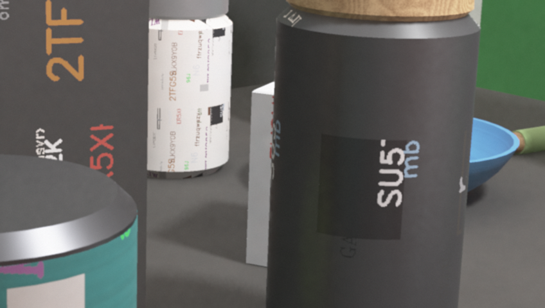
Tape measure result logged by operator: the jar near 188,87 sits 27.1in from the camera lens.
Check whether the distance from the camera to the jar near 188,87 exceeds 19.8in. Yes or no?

Yes.

